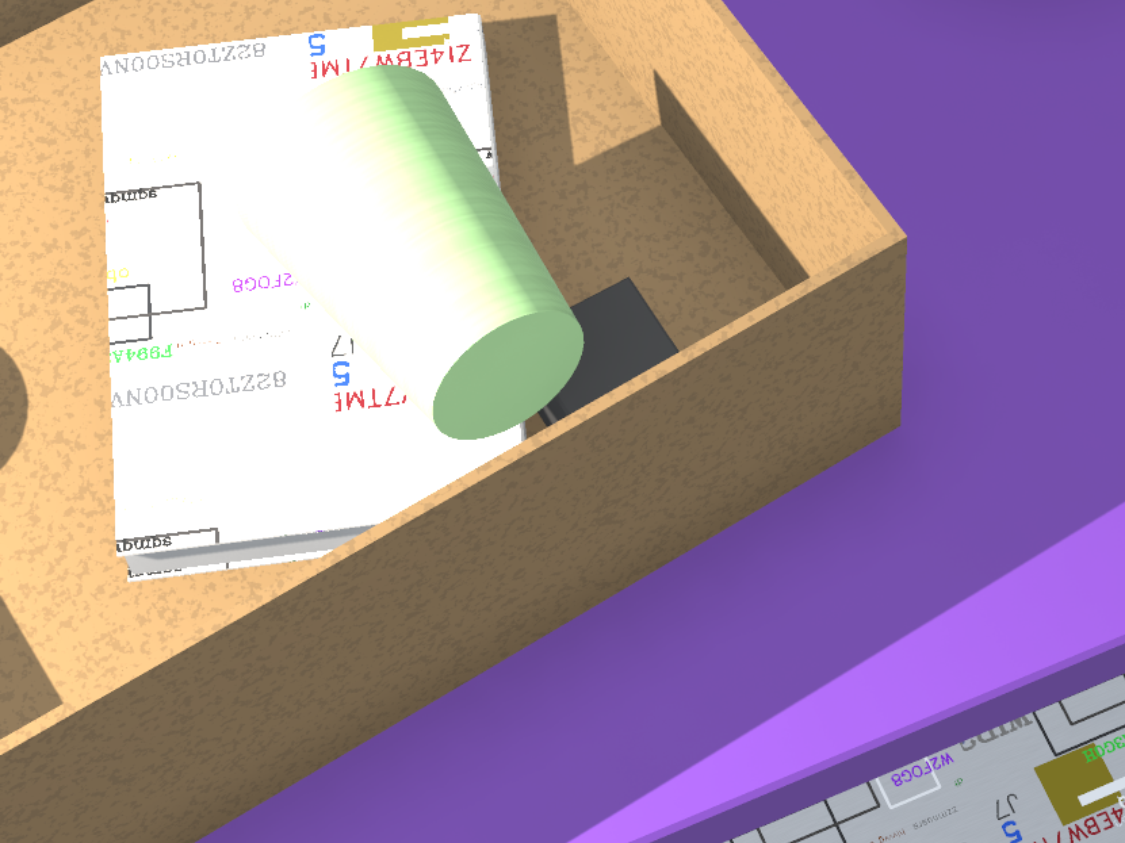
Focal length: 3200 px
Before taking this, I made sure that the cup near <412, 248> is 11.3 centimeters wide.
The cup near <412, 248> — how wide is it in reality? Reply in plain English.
According to the information above, 11.3 centimeters.
